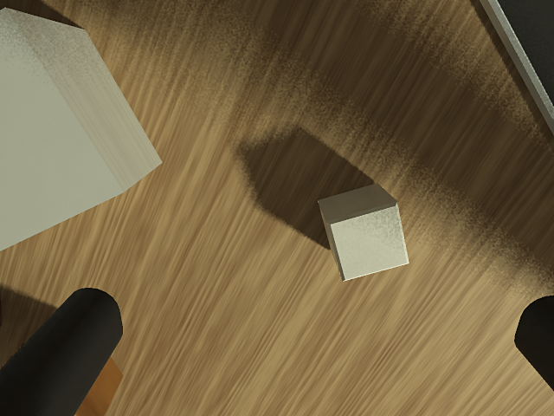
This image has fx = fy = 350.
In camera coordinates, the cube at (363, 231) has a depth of 0.147 metres.
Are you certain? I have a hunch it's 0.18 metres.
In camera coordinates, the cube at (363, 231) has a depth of 0.147 metres.
